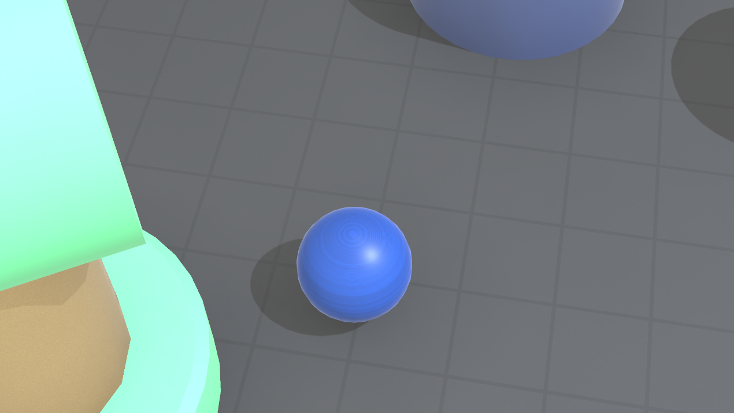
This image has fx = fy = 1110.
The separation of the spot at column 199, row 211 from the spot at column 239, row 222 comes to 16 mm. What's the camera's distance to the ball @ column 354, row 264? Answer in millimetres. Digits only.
351
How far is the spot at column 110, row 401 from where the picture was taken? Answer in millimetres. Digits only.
329
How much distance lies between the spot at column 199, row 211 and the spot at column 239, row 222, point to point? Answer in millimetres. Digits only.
16
